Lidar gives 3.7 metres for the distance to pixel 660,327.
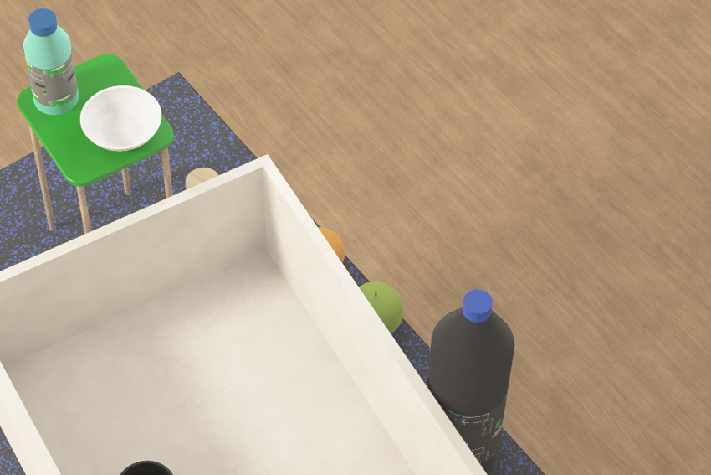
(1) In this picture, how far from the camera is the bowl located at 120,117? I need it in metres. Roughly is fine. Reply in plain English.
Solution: Measured from the camera, the bowl located at 120,117 is 2.5 metres away.
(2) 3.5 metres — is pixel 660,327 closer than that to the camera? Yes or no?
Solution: No.
